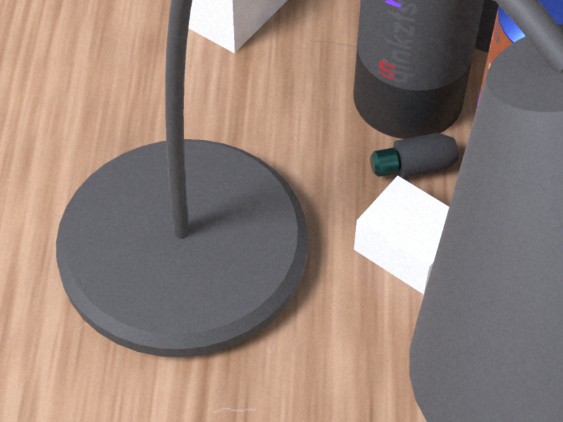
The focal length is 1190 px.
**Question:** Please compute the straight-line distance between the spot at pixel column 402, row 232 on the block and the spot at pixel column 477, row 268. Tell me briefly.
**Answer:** Looks like 26.8 cm.

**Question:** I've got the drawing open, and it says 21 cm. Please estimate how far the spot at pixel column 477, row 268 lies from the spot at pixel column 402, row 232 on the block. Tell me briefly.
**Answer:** Using the given value, 21 cm.

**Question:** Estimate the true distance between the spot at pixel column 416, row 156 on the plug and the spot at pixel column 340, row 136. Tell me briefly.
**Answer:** 3.9 cm

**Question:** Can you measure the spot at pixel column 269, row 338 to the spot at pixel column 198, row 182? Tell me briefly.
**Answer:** Straight line: 6.9 cm.

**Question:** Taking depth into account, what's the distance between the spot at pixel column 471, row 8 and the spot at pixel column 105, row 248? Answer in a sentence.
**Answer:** I get 16.3 cm.

